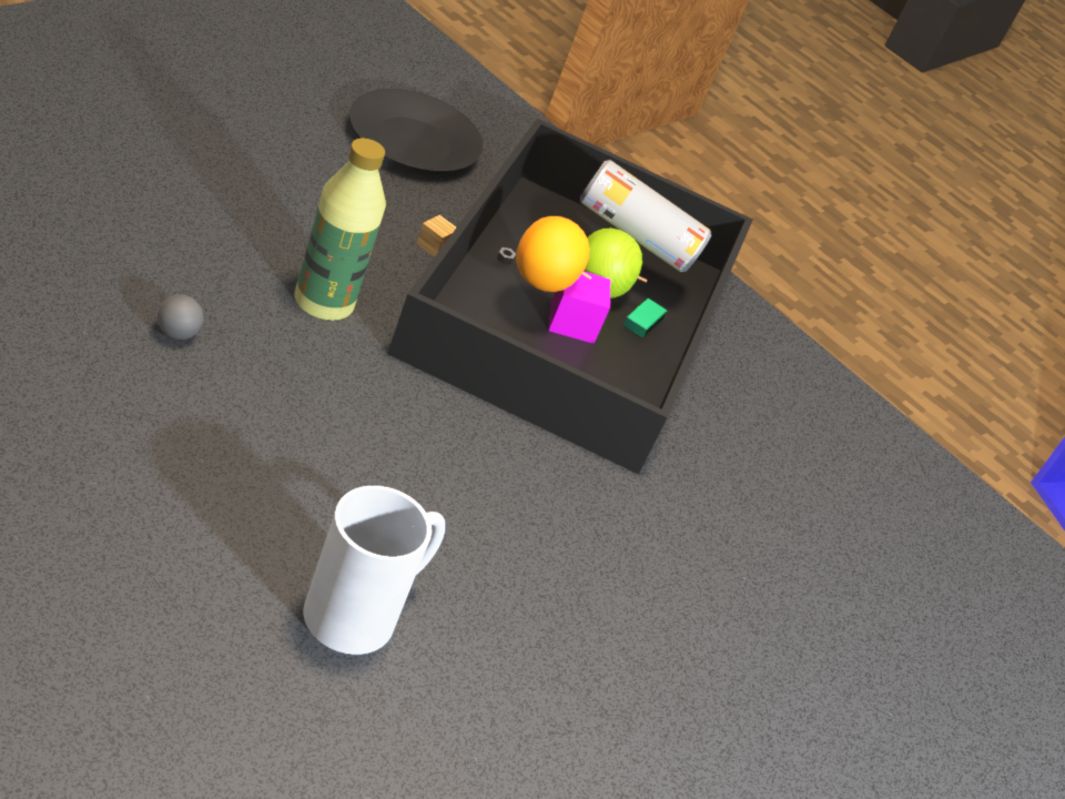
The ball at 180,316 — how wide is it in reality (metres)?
Somewhere near 0.04 meters.
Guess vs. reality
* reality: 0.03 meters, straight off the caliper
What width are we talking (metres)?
0.03 meters
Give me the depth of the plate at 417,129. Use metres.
That's 1.38 meters.
